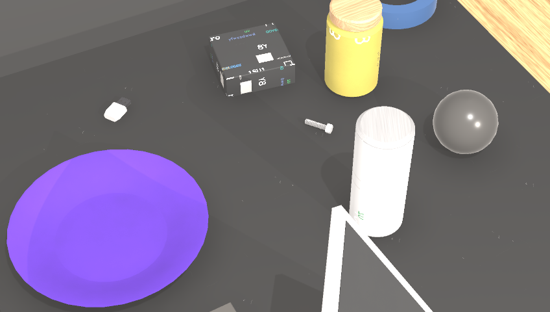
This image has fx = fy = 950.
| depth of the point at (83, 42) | 122.5 cm. |
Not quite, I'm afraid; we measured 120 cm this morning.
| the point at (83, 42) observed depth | 120 cm. |
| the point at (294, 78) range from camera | 105.1 cm. |
